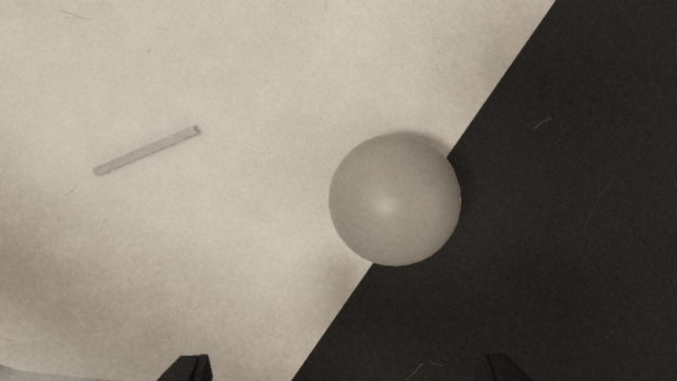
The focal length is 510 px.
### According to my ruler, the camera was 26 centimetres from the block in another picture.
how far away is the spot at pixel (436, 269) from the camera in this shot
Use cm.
It's 21.1 centimetres away.

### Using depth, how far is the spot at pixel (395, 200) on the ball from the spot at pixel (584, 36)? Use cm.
Around 8.3 centimetres.

